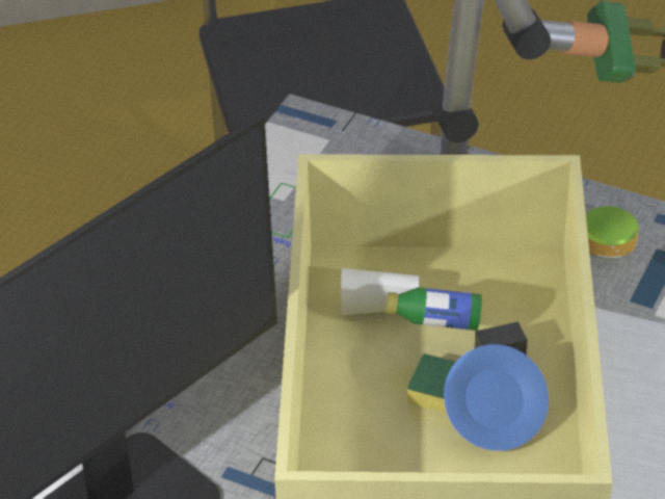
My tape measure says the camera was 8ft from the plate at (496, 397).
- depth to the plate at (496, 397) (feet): 8
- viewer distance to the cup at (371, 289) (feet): 8
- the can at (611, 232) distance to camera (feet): 9
